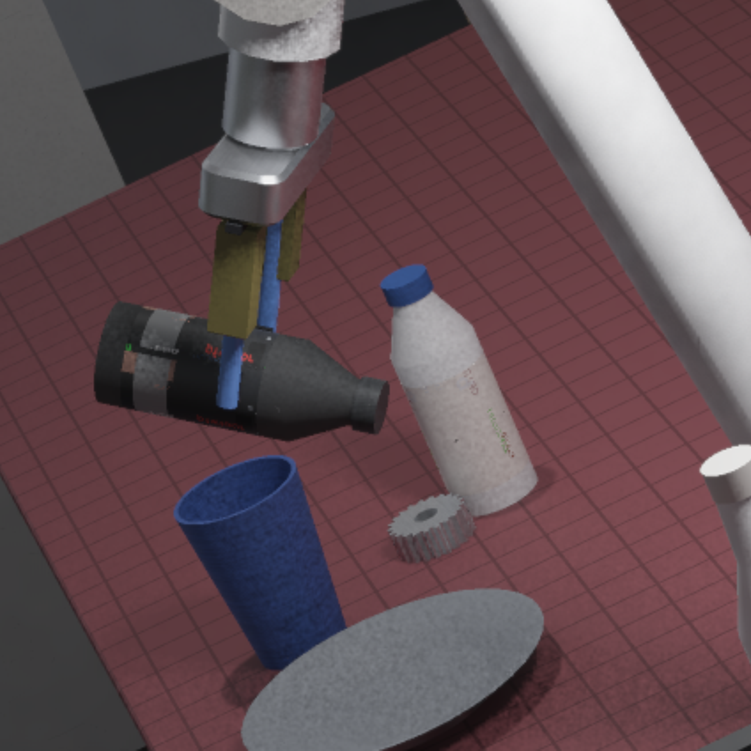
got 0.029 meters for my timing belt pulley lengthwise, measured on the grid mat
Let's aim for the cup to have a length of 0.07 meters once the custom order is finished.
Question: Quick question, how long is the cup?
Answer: 0.12 meters

